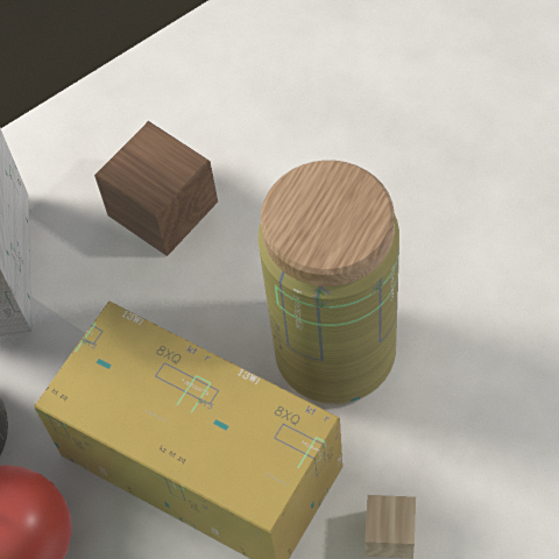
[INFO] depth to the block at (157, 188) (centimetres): 76
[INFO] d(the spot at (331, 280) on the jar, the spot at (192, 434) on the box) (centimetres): 11
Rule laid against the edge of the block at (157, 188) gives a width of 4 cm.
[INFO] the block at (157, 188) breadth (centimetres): 4
